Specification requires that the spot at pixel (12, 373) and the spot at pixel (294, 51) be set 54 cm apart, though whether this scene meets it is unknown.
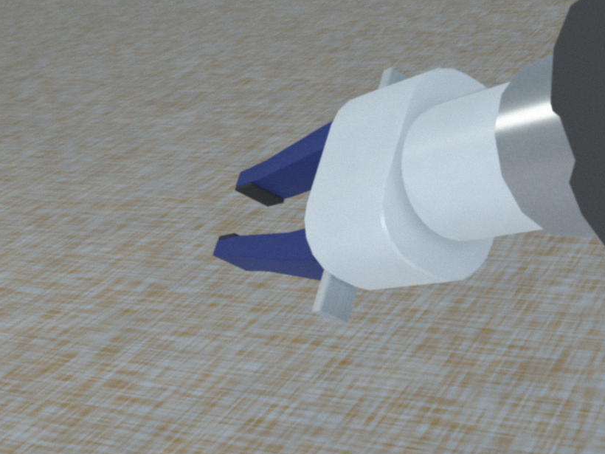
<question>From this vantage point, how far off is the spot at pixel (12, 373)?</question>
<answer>110 cm</answer>
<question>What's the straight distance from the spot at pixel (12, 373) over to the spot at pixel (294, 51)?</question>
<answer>135.8 cm</answer>
